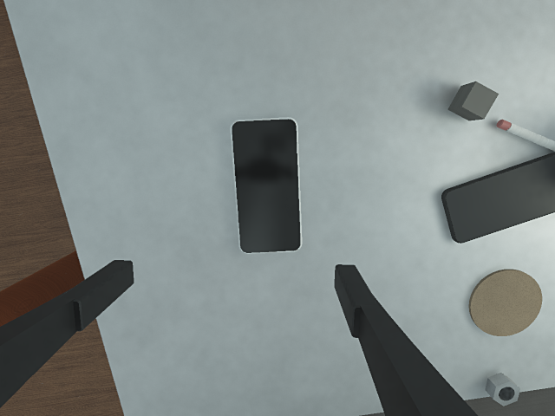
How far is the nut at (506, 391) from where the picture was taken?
about 44 centimeters
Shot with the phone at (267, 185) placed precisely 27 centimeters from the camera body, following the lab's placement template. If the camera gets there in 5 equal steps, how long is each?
5.4 centimeters
